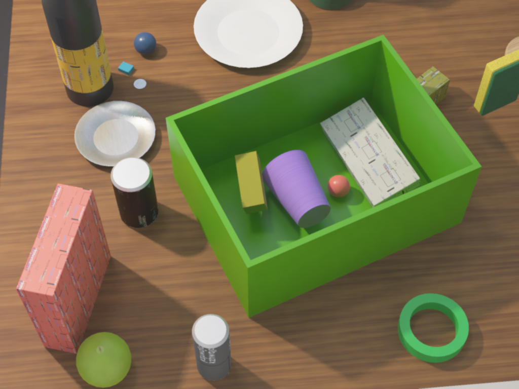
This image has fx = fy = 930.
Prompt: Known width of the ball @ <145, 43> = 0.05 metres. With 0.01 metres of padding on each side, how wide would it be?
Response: 0.07 metres

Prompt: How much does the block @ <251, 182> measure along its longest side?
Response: 0.12 metres

